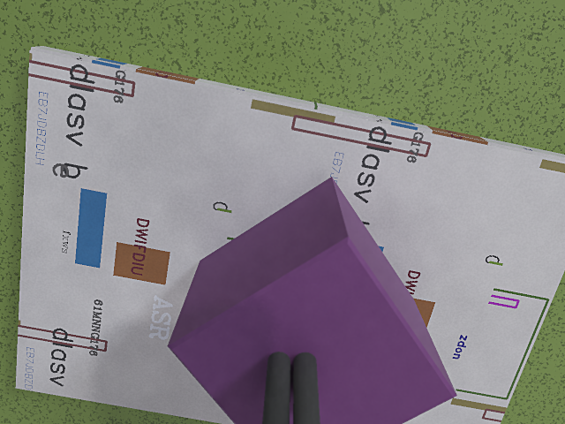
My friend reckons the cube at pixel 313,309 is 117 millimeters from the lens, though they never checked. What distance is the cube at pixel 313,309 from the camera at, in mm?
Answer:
Around 139 mm
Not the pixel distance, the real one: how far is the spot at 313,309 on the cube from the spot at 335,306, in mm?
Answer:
Around 6 mm
